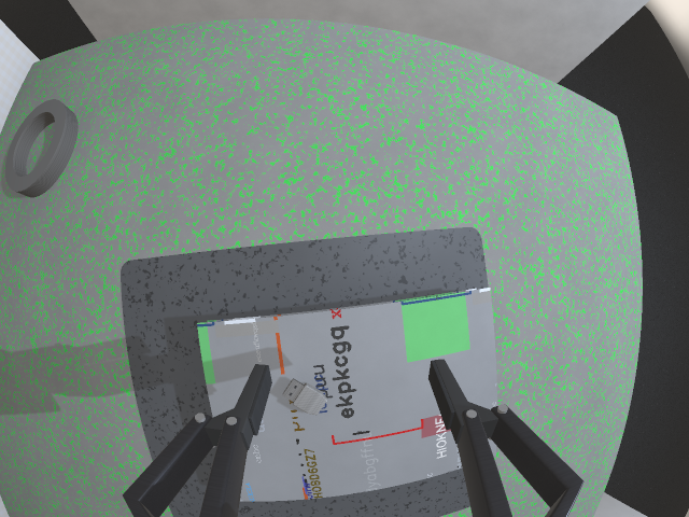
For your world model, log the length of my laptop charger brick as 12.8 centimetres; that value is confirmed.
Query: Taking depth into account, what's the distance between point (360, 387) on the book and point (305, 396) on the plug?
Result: Close to 3.9 centimetres.
